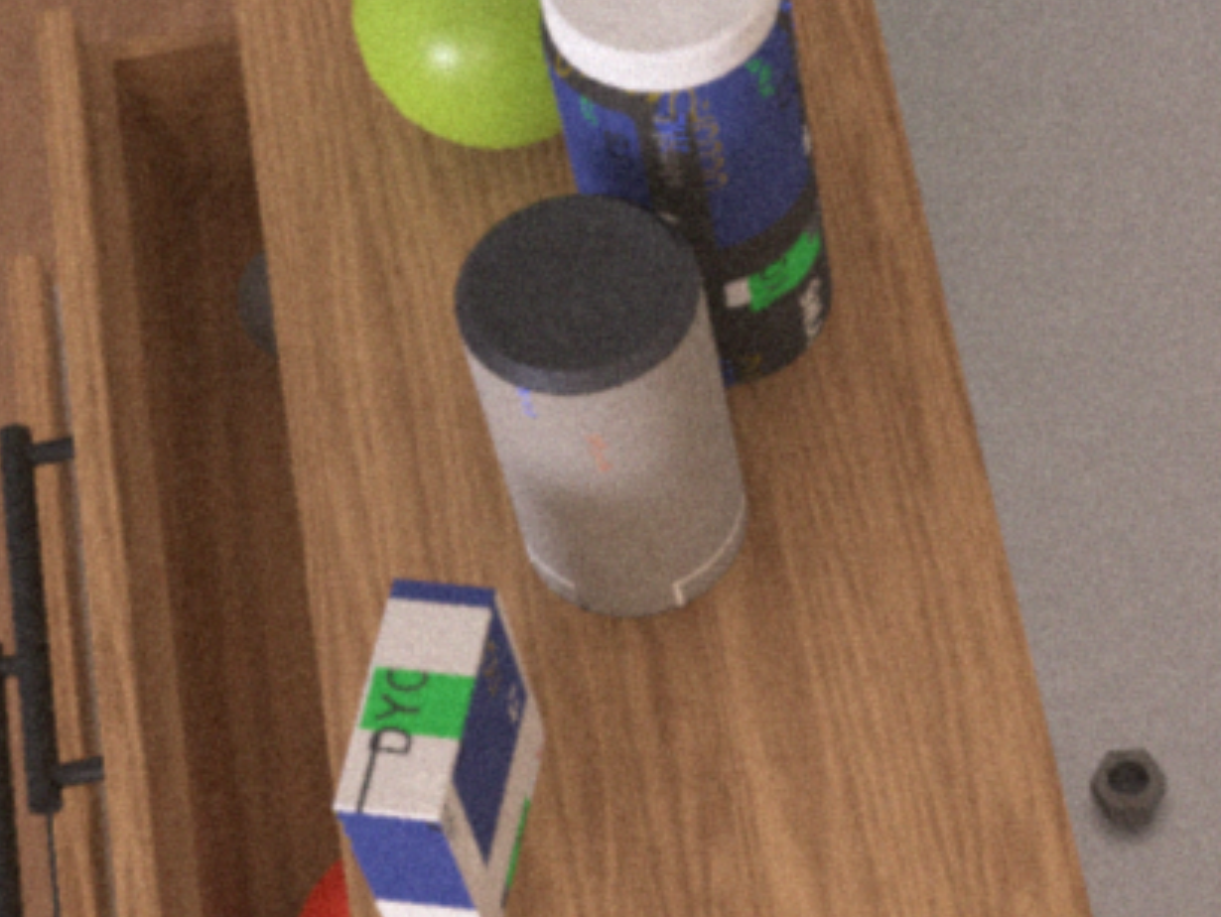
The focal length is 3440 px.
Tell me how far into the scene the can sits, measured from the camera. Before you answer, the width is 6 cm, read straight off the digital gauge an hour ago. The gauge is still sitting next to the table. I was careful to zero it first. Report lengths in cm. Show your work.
Real size: about 6.0 cm, as given
Opposite edges: (495, 439), (720, 369)
Apparent size = sqrt((720 - 495)^2 + (439 - 369)^2) = 236 px
Depth = focal length * real size / apparent size = 3440 * 6.0 / 236 = 87.5 cm
